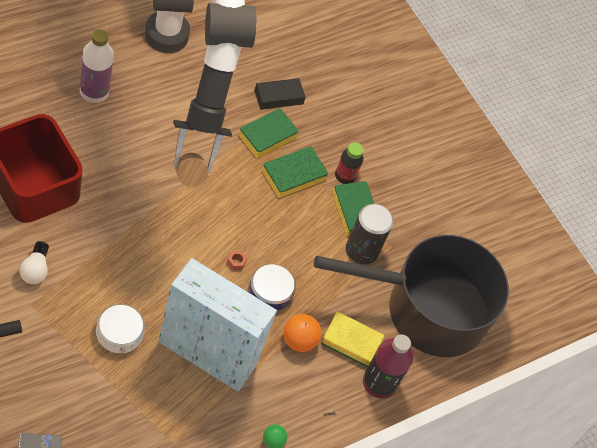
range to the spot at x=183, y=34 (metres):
2.81
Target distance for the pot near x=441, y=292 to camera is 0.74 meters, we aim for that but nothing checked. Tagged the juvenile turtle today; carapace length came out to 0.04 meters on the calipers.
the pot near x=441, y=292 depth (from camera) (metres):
2.64
